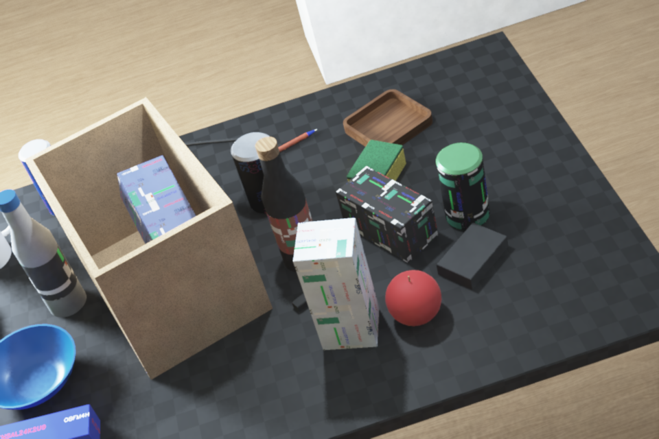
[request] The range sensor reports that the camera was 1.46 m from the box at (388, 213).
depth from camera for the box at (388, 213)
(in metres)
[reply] 1.46 m
